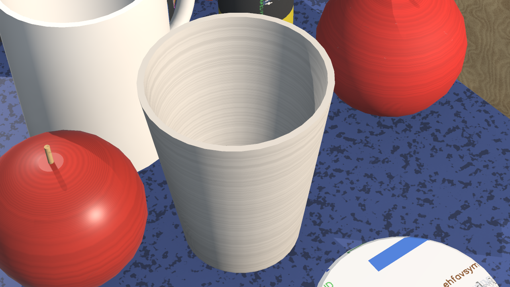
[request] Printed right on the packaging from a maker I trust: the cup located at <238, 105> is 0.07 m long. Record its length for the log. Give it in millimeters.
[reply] 70 millimeters
